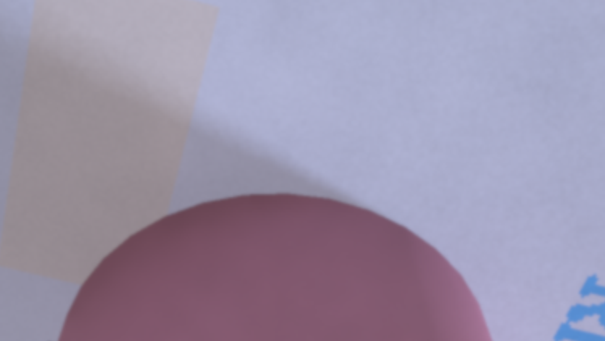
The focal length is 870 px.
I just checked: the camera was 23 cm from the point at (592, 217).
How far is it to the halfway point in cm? 11.5 cm
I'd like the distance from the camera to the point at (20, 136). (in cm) 21.4 cm
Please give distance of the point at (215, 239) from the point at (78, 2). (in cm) 6.3 cm
